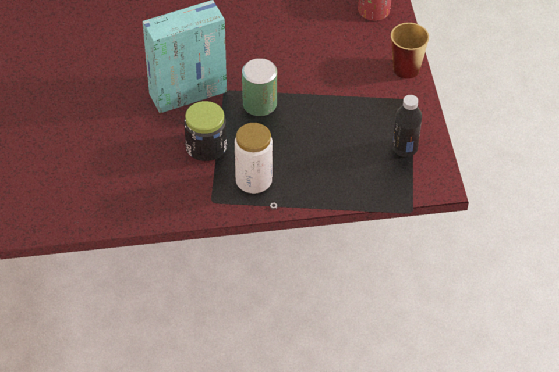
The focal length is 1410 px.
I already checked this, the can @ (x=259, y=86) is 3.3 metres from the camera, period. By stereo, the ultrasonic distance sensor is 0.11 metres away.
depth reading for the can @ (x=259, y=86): 3.3 metres
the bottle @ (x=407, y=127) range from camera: 3.23 metres
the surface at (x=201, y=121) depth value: 3.22 metres
